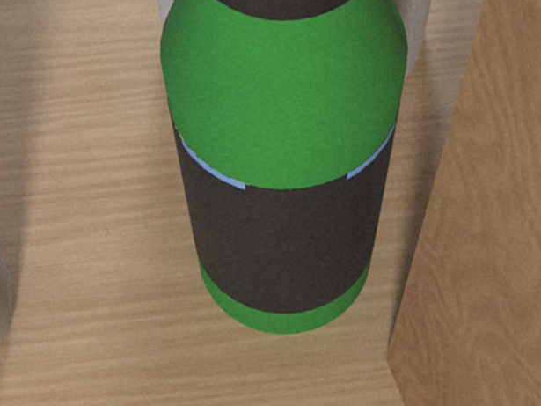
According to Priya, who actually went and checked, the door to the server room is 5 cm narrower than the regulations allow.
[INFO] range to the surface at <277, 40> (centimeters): 16
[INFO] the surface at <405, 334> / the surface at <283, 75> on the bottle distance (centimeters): 8
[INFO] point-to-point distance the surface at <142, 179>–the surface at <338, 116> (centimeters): 12
